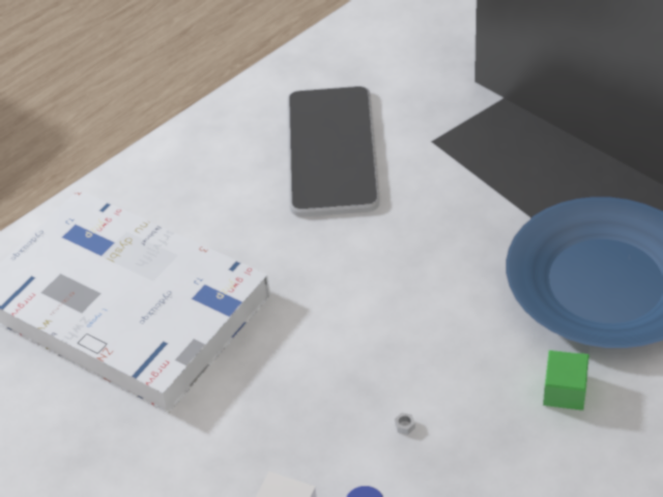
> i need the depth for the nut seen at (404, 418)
About 899 millimeters.
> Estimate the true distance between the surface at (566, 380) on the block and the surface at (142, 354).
About 298 millimeters.
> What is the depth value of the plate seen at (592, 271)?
About 978 millimeters.
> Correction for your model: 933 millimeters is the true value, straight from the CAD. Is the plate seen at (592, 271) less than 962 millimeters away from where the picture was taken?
Yes.
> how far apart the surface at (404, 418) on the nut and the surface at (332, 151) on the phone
About 263 millimeters.
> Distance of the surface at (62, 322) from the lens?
About 907 millimeters.
